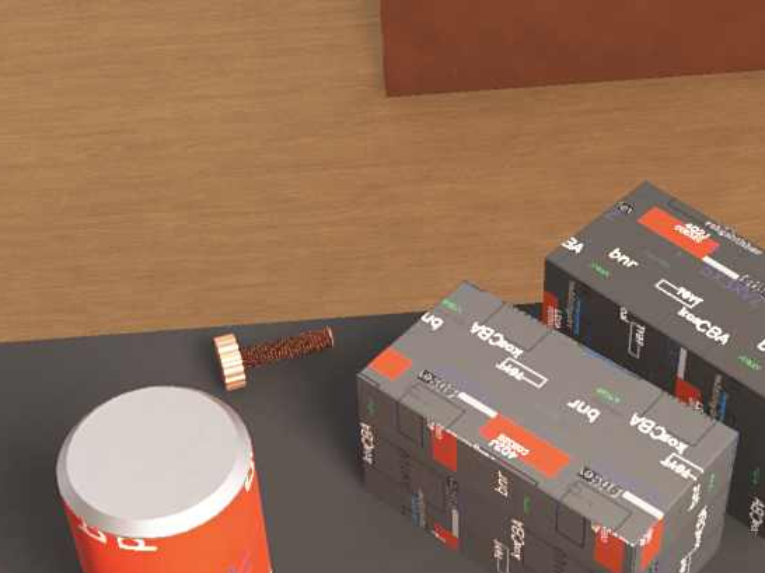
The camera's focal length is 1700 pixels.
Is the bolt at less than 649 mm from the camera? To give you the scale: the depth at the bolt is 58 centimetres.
yes
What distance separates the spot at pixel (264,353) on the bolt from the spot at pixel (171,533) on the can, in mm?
roughly 158 mm
